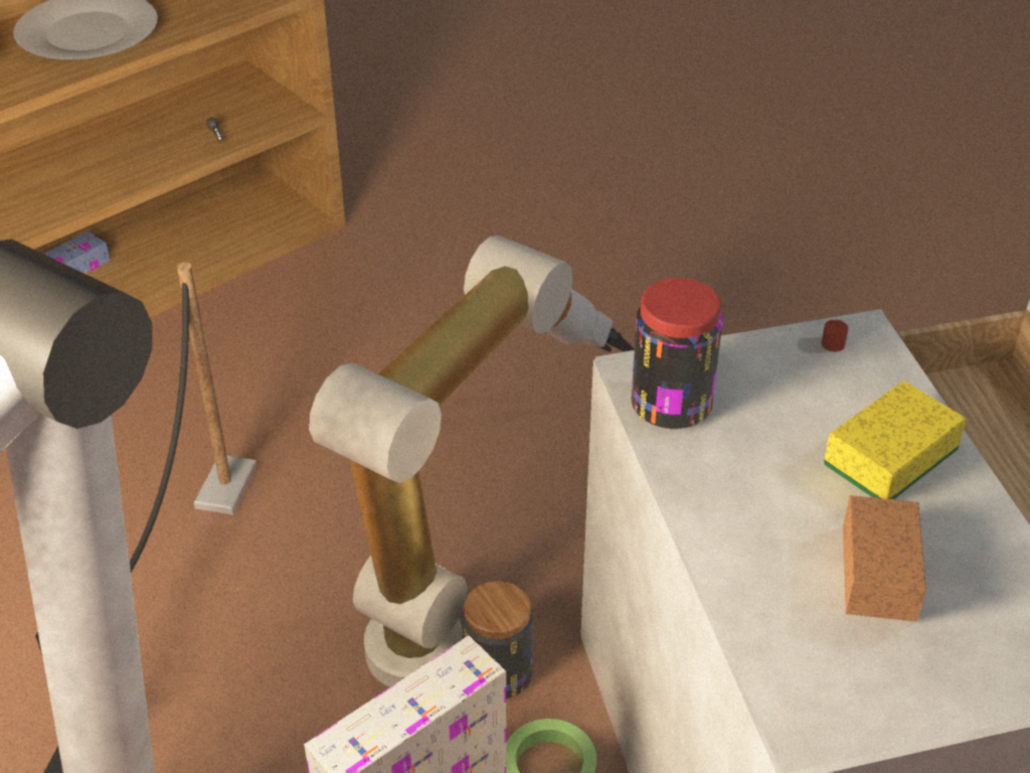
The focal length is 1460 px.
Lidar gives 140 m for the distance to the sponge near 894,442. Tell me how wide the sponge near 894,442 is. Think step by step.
140 m can't be right, so I'll go by the picture.
Depth: about 135.1 cm
Opposite edges: (867, 405), (922, 476)
Apparent span = sqrt((922 - 867)^2 + (476 - 405)^2) = 90 px
Real span = depth * apparent span / focal length = 135.1 * 90 / 1460 = 8.3 cm
